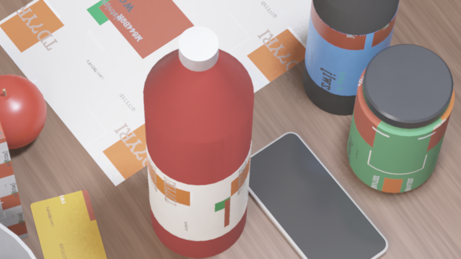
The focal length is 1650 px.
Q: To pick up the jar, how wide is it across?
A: 0.08 m
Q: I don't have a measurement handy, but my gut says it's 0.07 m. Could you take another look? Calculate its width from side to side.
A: 0.08 m
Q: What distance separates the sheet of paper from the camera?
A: 1.58 m
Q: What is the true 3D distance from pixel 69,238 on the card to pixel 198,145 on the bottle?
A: 0.26 m
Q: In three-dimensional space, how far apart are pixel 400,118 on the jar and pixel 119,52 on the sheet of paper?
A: 0.32 m
